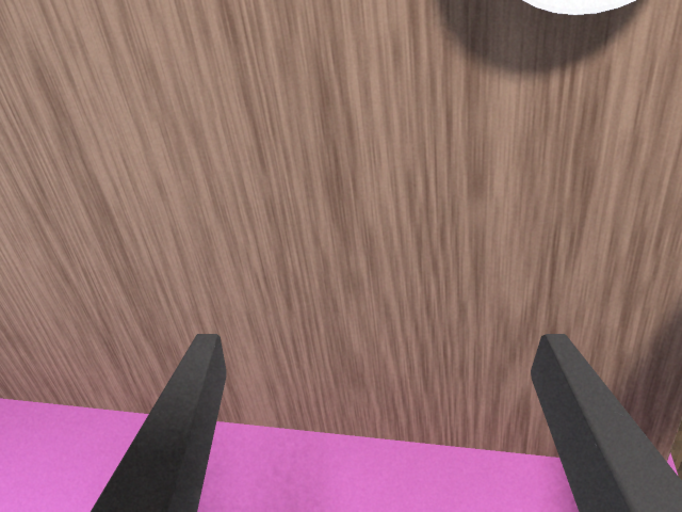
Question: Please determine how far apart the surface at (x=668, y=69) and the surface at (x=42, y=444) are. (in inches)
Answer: It comes to 31.6 inches.

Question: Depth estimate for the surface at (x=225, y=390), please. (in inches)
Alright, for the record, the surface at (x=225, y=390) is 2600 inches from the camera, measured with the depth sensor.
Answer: Roughly 25.8 inches. The 2600 inches figure must have the wrong number or unit.

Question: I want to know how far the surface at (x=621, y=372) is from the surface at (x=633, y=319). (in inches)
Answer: About 2.6 inches, straight-line.

